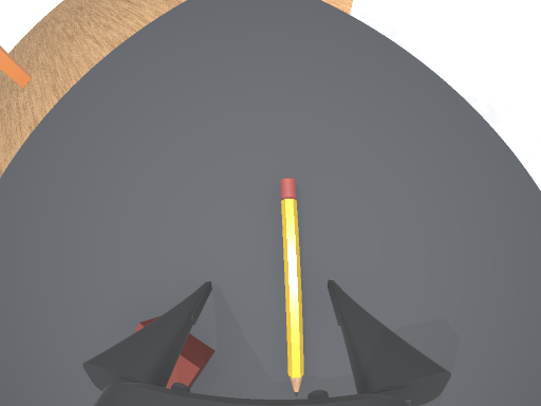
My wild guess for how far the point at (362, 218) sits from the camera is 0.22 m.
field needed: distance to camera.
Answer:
approx. 0.14 m
